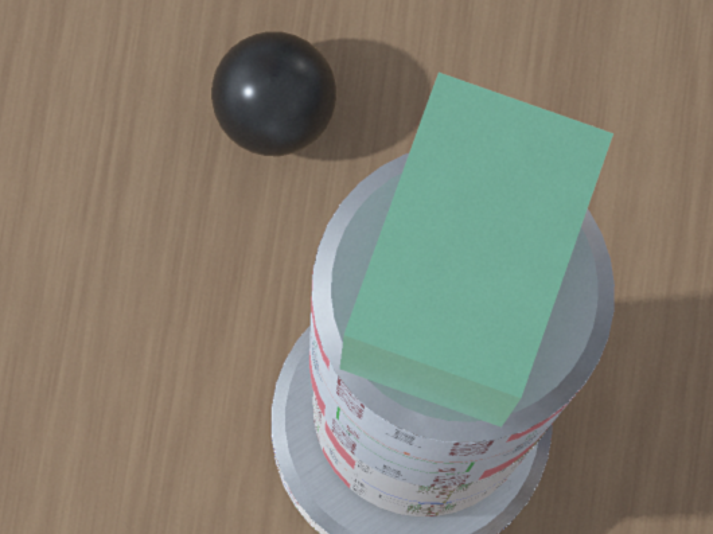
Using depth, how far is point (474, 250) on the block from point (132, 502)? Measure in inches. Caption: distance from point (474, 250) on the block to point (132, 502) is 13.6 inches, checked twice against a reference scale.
13.6 inches

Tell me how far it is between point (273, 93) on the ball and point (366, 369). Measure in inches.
11.1 inches

